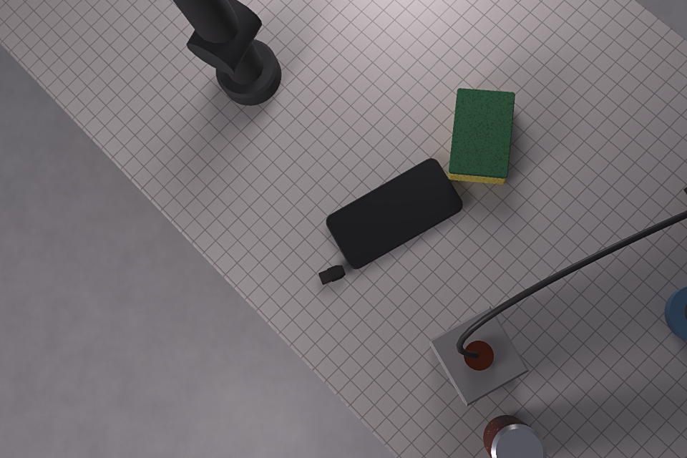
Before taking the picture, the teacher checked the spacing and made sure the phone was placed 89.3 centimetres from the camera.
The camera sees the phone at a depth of 89.3 centimetres.
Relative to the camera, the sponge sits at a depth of 86.8 centimetres.
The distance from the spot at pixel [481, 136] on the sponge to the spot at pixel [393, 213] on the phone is 13.9 centimetres.
